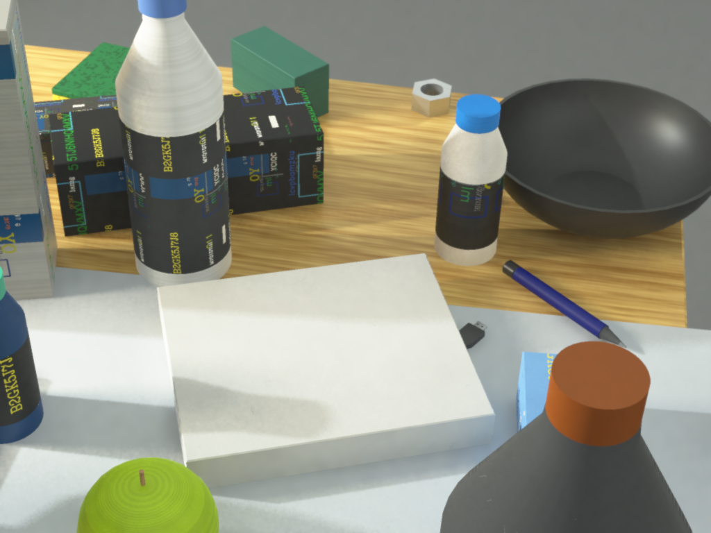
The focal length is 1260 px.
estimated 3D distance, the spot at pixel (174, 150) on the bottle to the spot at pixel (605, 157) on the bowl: 0.379 meters
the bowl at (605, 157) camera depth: 1.018 meters
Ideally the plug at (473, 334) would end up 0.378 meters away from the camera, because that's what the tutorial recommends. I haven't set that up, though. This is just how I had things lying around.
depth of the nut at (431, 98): 1.066 meters
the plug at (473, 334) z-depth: 0.852 meters
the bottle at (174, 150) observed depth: 0.815 meters
